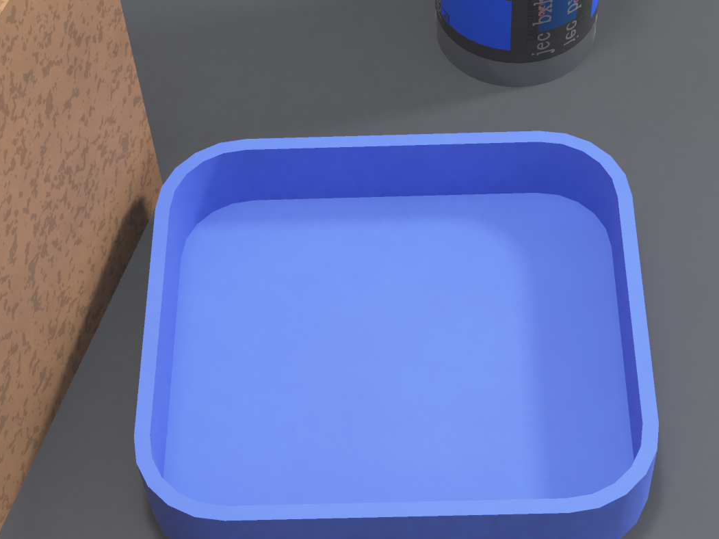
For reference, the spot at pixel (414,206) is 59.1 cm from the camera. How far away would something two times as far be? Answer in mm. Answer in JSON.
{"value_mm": 1182}

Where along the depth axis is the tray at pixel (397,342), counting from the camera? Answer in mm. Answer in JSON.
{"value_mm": 558}

